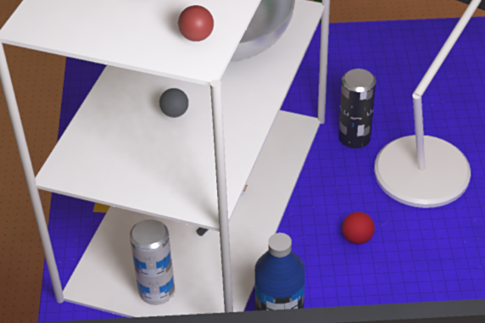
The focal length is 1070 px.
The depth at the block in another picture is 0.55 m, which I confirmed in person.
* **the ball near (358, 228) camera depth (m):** 1.58
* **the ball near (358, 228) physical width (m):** 0.05
